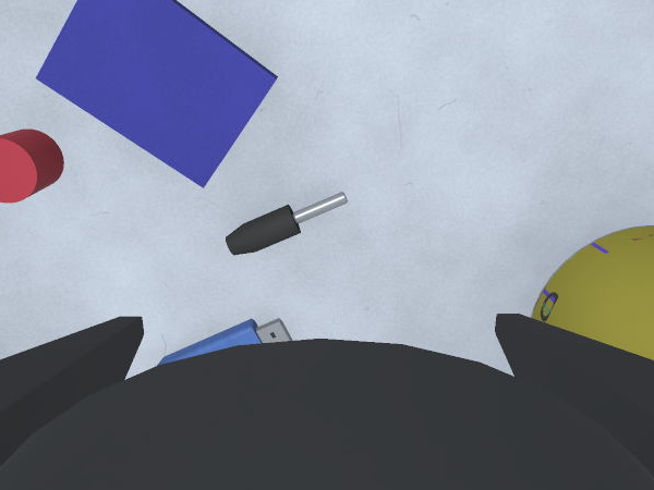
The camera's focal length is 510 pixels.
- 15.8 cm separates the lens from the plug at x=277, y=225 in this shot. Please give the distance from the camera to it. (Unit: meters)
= 0.158
